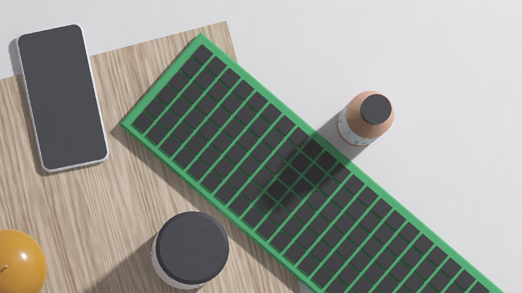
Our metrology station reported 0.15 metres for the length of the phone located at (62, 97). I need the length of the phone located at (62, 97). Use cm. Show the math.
Actual size = 15.0 cm (from the question)
No estimate is needed, so the answer is 15.0 cm.
